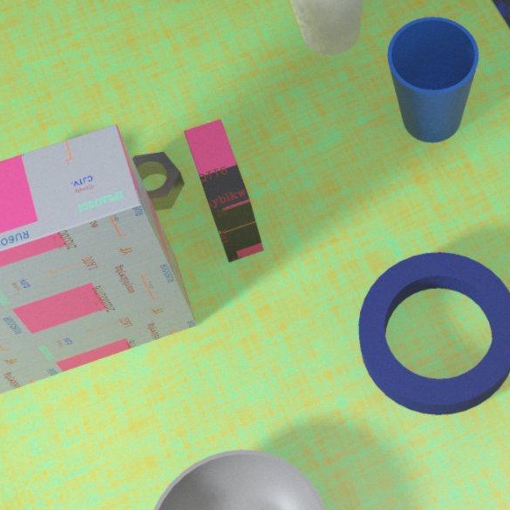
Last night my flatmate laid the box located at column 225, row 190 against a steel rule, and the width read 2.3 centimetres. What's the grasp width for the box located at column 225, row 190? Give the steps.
Real span = 2.3 cm (from the question)
There's nothing to calculate: the width is 2.3 cm.
